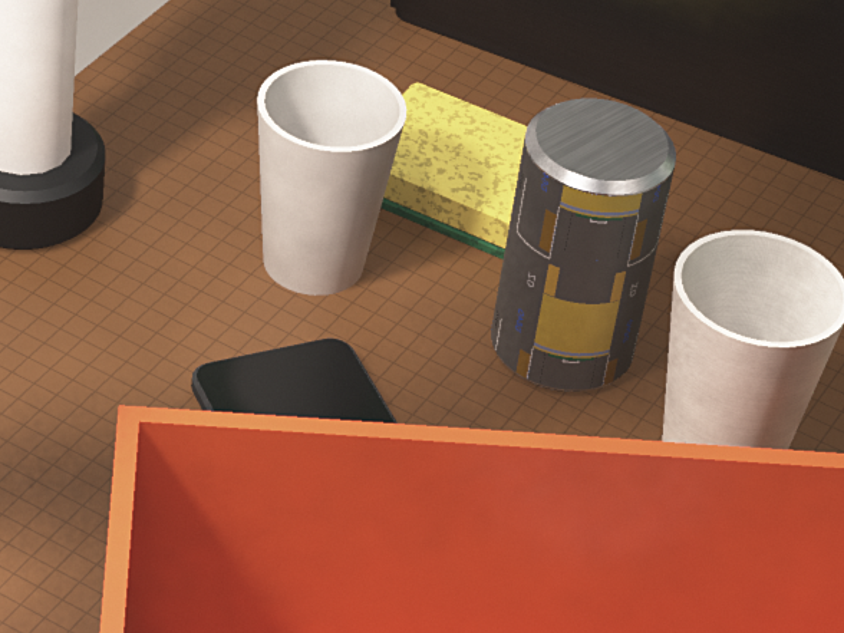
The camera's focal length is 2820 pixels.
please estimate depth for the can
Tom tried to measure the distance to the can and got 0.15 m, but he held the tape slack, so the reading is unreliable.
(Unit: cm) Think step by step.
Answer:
Real size: about 6.4 cm
Edge pixels: (508, 230), (653, 259)
Size in the image = sqrt((653 - 508)^2 + (259 - 230)^2) = 148 px
Depth = focal length * real size / size in the image = 2820 * 6.4 / 148 = 121.9 cm
